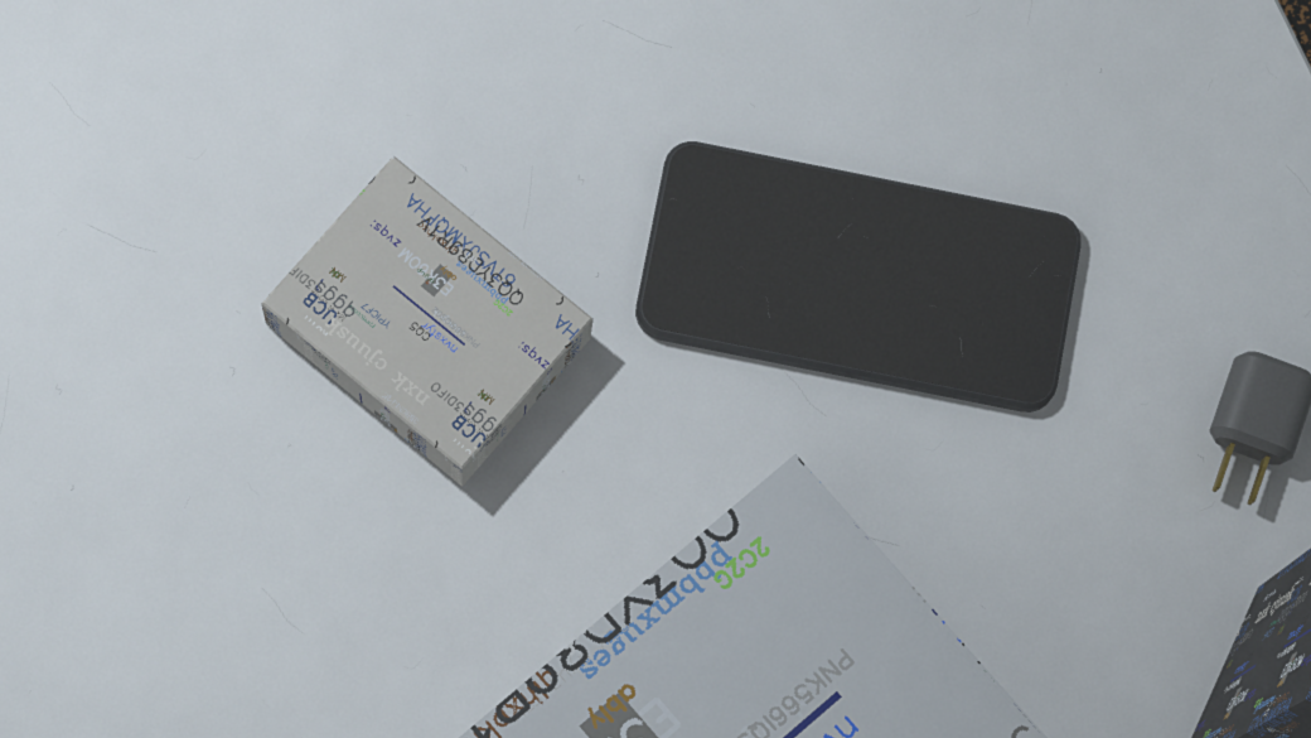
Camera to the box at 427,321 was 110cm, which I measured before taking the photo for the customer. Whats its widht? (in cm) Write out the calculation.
Depth ≈ 110.0 cm, as given
Endpoints: (324, 234), (531, 406)
Apparent span = √((531 - 324)² + (406 - 234)²) = 269 px
Focal length ≈ 3130 px
Real span = depth × apparent span / focal length = 110.0 × 269 / 3130 = 9.5 cm
